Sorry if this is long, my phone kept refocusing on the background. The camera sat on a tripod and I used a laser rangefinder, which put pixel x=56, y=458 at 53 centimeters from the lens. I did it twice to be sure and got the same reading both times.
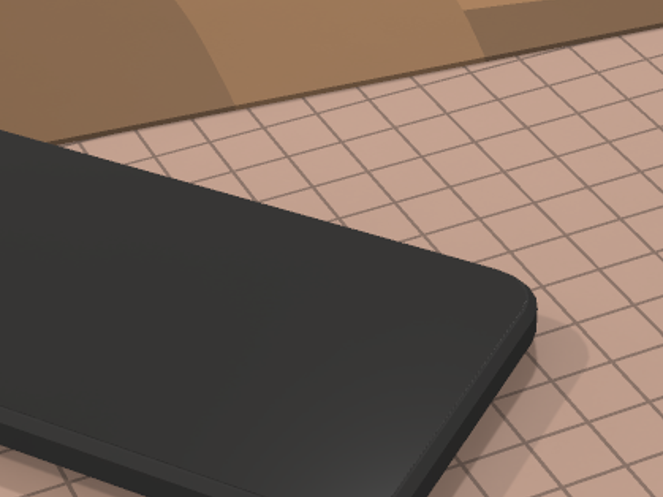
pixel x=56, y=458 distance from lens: 53 centimeters.
